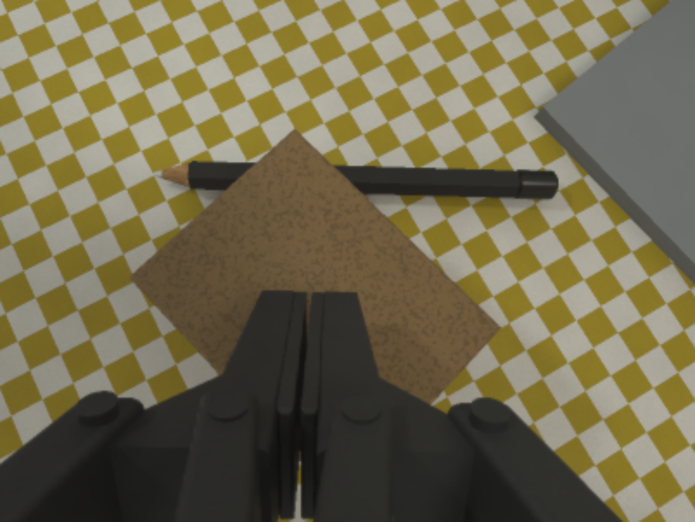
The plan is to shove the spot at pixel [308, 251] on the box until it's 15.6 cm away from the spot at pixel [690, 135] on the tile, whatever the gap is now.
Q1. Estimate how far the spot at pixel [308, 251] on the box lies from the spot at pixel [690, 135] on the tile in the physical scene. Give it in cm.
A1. roughly 14.4 cm

